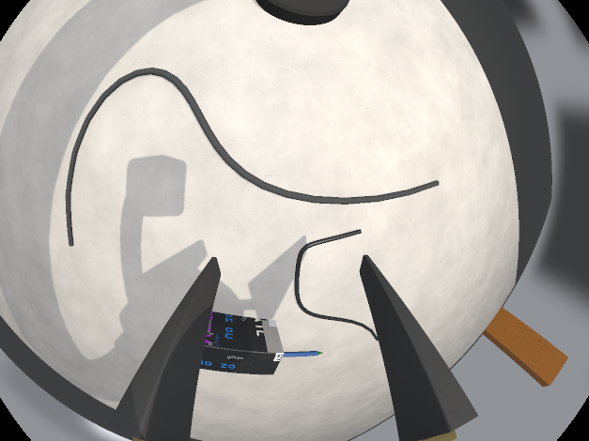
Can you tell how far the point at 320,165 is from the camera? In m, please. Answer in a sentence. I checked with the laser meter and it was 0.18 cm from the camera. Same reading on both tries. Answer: I think there's been a mix-up: it looks like 0.18 m, not 0.18 cm.
